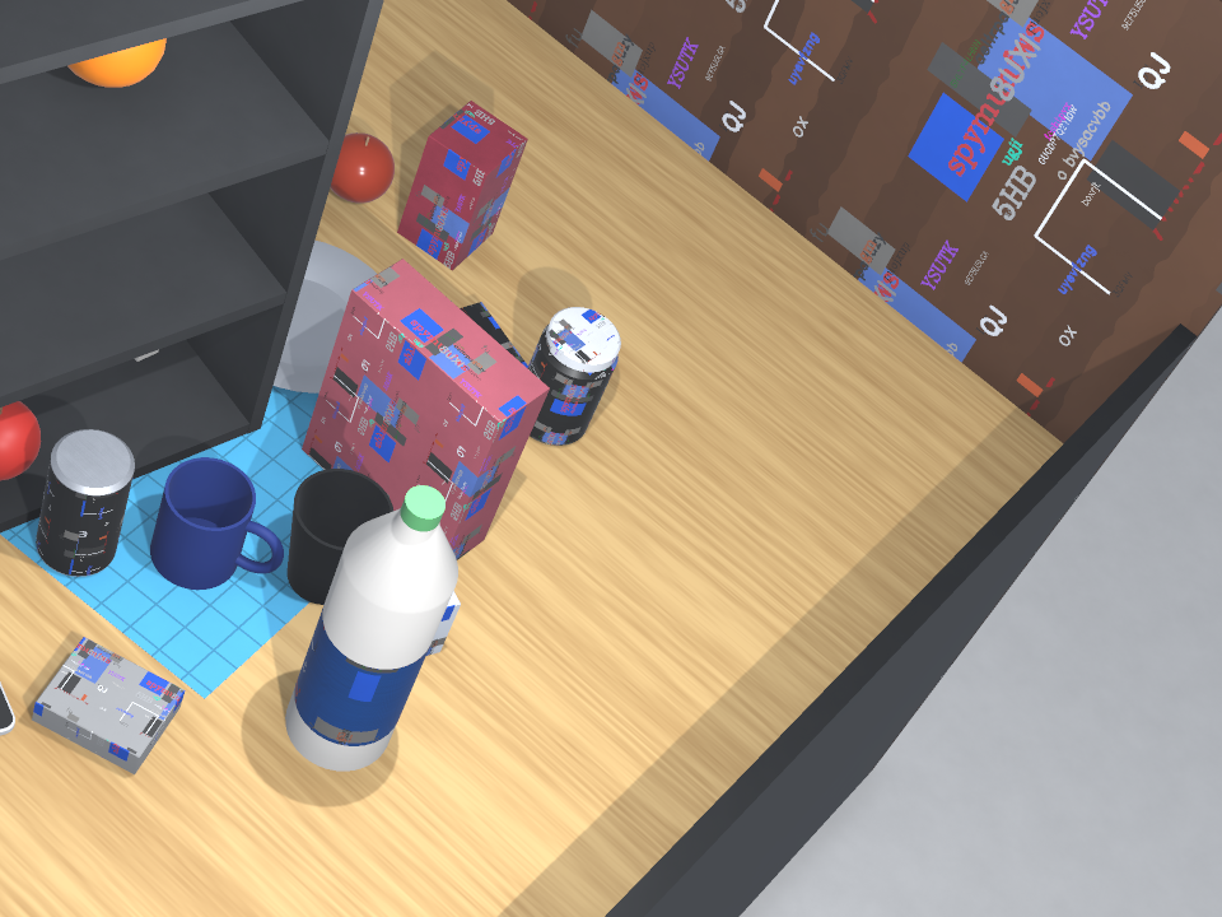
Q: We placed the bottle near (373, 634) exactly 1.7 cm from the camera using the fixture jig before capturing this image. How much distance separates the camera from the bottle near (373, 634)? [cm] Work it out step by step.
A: 1.7 cm can't be right, so I'll go by the picture.
Physical size ≈ 8.5 cm
Edges: (323, 608), (429, 646)
Size in the image = √((429 - 323)² + (646 - 608)²) = 113 px
Focal length ≈ 2260 px
Depth = focal length × physical size / size in the image = 2260 × 8.5 / 113 = 170.0 cm
